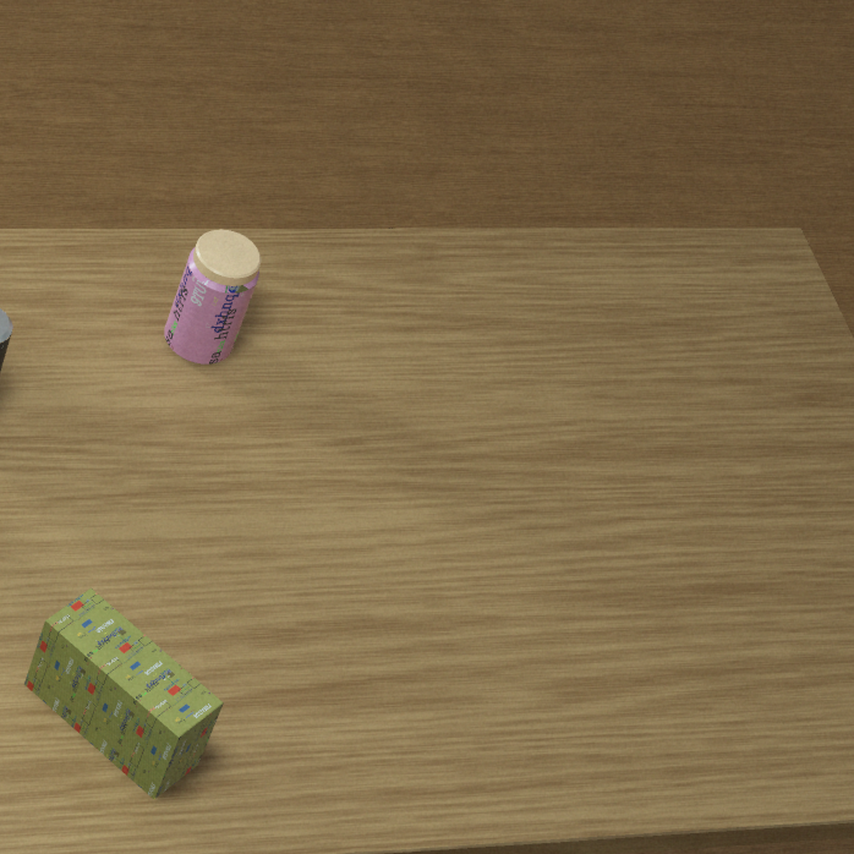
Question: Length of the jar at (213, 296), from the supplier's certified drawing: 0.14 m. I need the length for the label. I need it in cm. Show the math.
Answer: Real size ≈ 14.0 cm (your figure)
There's nothing to calculate: the length is 14.0 cm.
